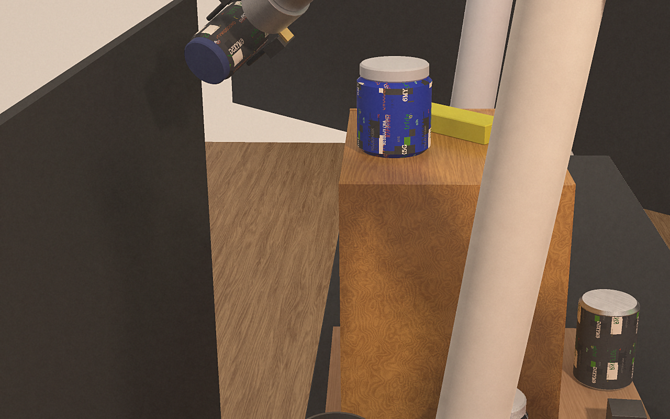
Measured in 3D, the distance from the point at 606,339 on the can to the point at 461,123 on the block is 13 inches.
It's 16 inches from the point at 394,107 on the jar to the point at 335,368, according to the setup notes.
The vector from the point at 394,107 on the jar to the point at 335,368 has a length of 16 inches.
